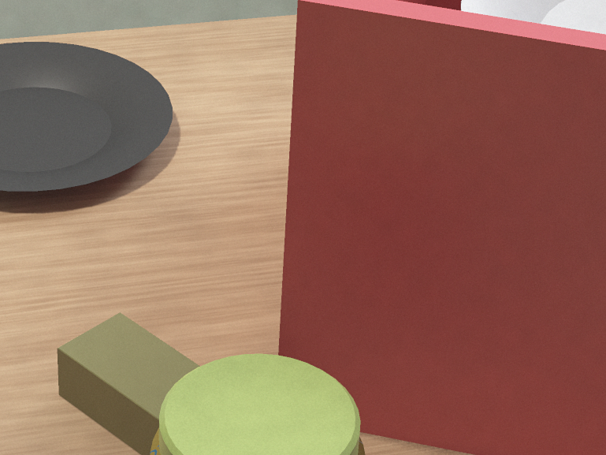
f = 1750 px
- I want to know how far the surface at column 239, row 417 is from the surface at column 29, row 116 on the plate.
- Around 41.8 cm.
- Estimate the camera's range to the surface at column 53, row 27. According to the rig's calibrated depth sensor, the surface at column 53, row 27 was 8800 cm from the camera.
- About 133.6 cm, going by the photo. Is 8800 cm a typo?
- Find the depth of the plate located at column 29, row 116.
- Around 101.7 cm.
